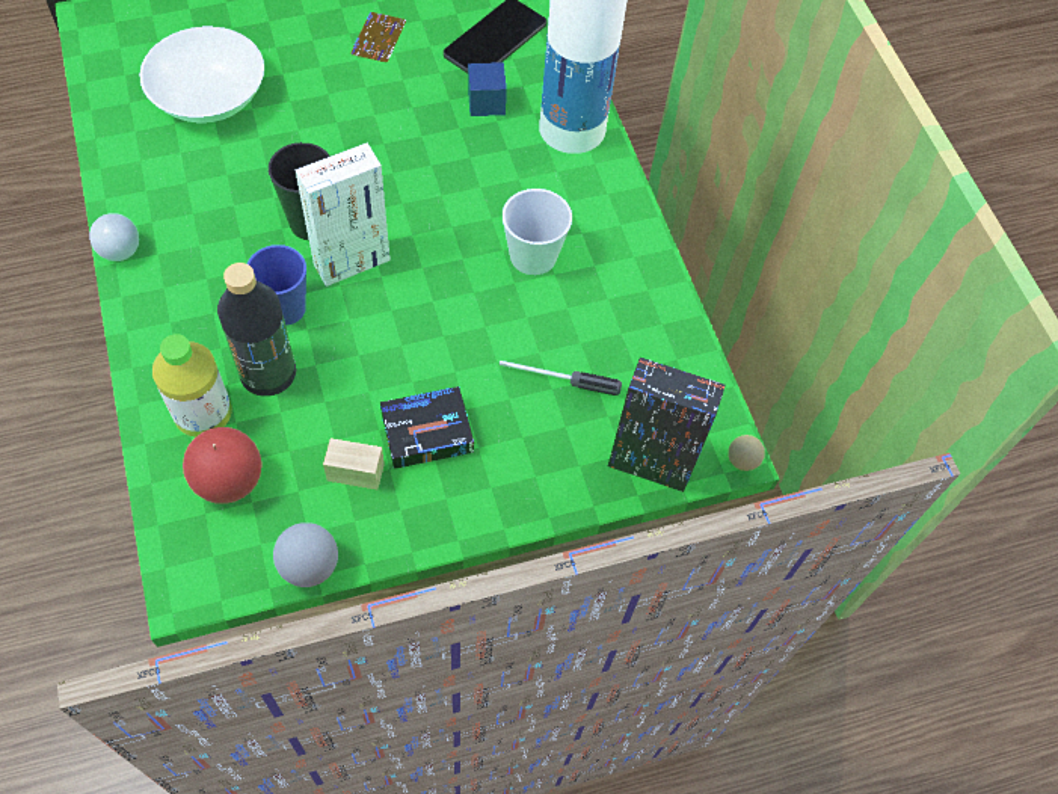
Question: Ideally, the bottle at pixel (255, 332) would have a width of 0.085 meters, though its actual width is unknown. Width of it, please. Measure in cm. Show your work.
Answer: Distance from the camera ≈ 117.5 cm
Endpoints: (227, 338), (283, 319)
Span in the image = √((283 − 227)² + (338 − 319)²) = 59 px
Focal length ≈ 1110 px
Actual span = distance from the camera × span in the image ÷ focal length = 117.5 × 59 ÷ 1110 = 6.2 cm
